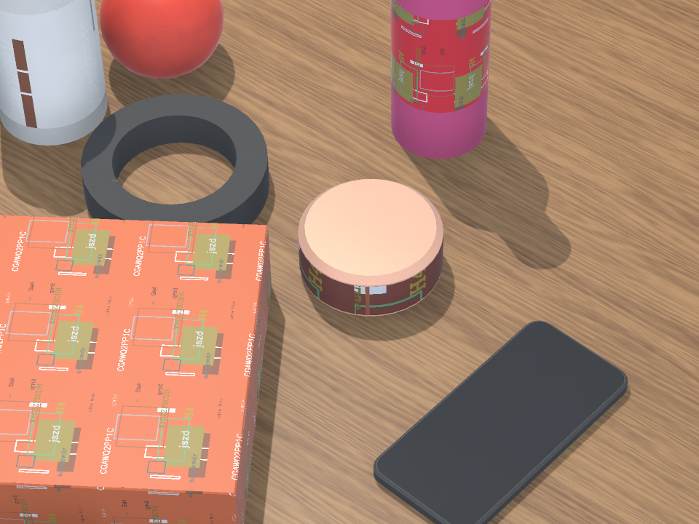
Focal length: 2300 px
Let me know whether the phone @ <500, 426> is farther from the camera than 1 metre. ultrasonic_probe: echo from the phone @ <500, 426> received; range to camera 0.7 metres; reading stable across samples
No
